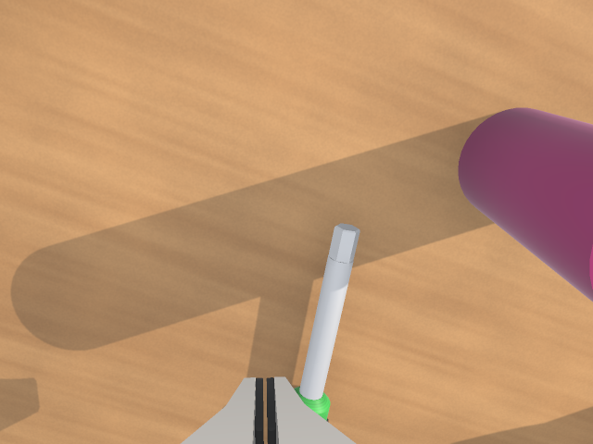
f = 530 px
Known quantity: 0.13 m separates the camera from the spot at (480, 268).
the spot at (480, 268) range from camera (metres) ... 0.13
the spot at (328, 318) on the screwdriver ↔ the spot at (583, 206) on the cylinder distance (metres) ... 0.062
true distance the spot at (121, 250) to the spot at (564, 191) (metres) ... 0.092
